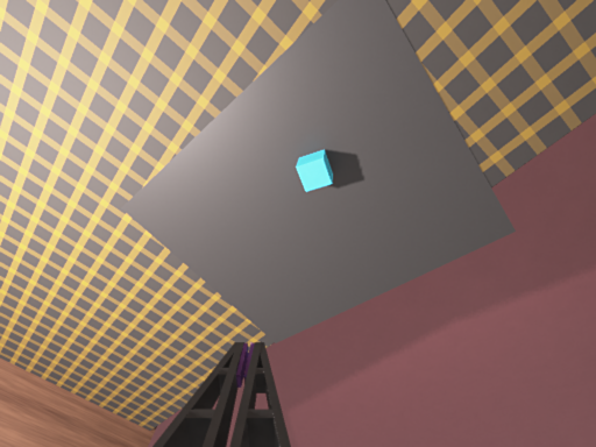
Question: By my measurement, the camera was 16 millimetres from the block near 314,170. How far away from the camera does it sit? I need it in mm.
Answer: That 16 millimetres doesn't fit this picture. I'd estimate 337 millimetres.

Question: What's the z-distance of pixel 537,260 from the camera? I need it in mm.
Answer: It's about 1229 millimetres away.

